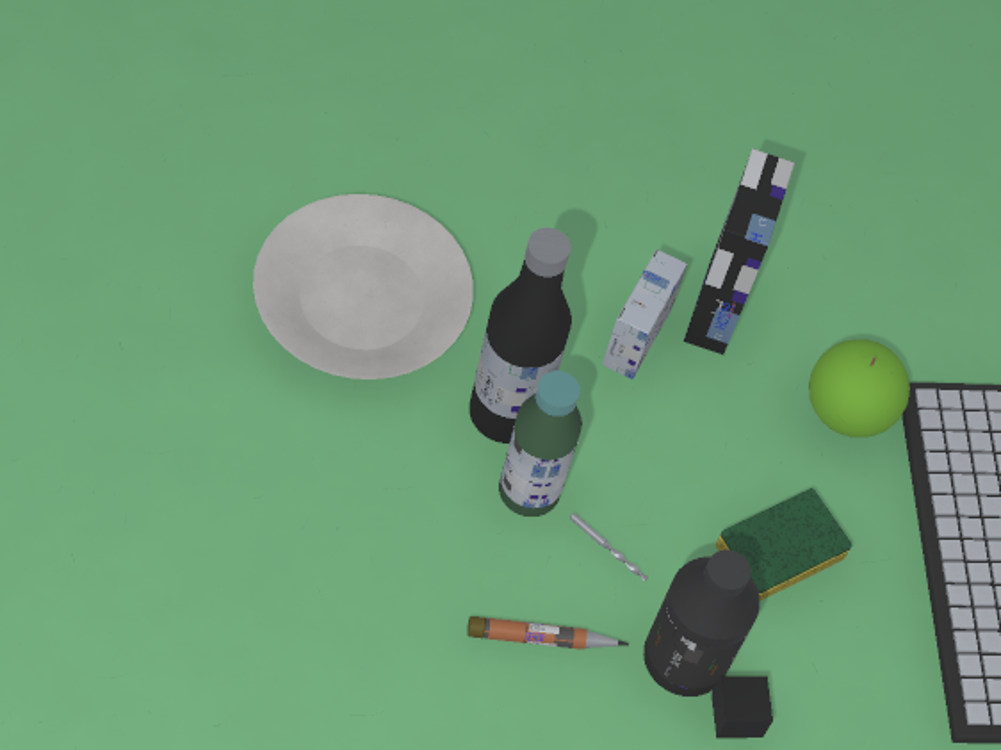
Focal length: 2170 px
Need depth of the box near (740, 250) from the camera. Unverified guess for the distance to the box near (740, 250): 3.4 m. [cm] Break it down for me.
Actual size ≈ 3.6 cm
Endpoints: (716, 243), (761, 260)
Size in the image = √((761 - 716)² + (260 - 243)²) = 48 px
Distance = focal length × actual size / size in the image = 2170 × 3.6 / 48 = 162.8 cm
